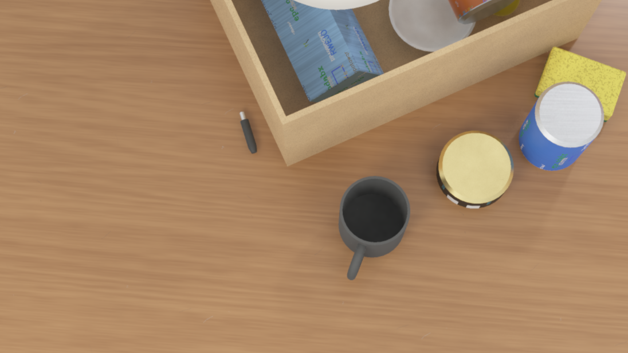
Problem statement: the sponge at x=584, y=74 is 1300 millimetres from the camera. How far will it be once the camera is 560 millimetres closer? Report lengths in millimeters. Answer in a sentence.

That would be 740 millimetres.

